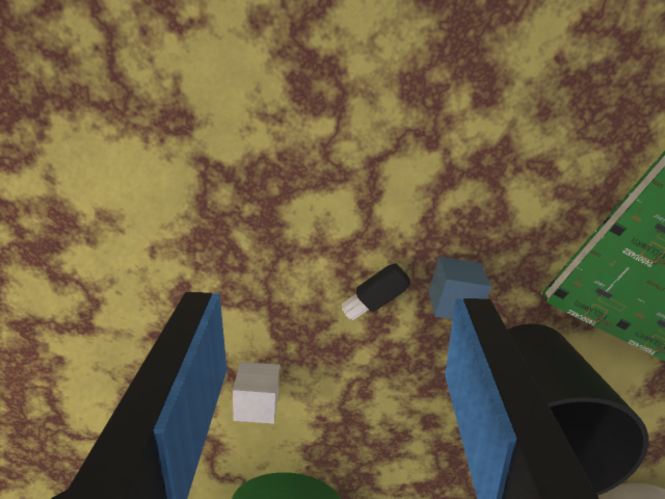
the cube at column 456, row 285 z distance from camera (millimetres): 311
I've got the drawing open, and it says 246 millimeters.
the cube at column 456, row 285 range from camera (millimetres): 246
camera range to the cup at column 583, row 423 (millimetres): 271
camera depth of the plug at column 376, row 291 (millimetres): 262
